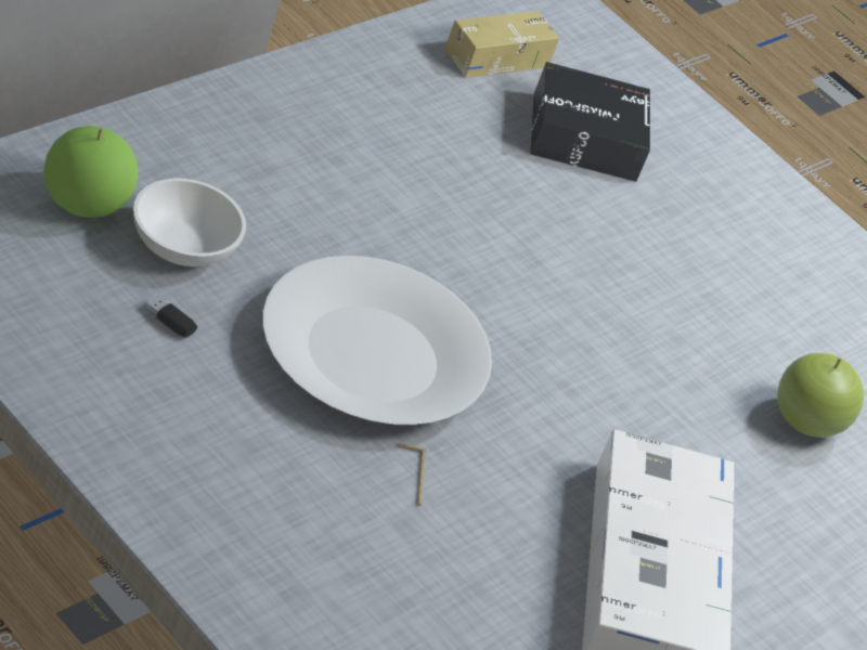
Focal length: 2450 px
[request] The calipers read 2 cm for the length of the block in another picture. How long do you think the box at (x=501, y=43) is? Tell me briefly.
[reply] Around 10 cm, longest side.
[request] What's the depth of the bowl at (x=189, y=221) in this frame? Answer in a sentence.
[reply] It's about 186 cm away.
